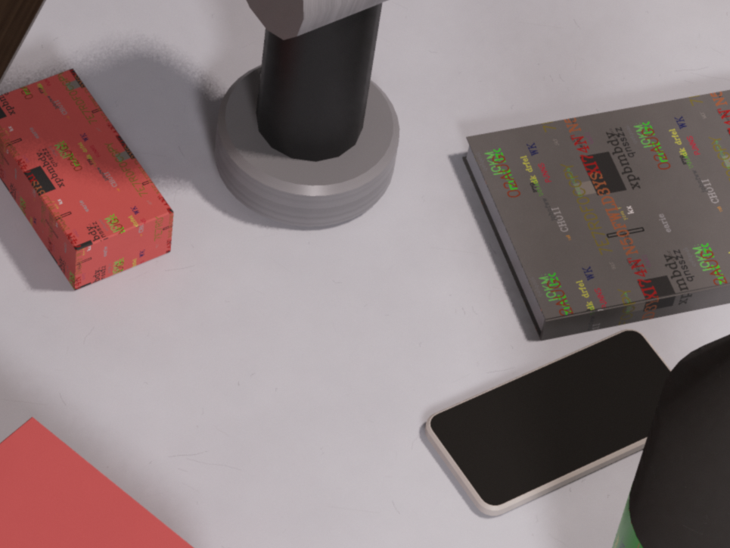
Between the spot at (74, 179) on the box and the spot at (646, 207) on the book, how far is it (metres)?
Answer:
0.32 m
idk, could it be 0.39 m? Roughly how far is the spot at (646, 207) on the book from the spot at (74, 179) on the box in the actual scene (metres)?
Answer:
0.32 m
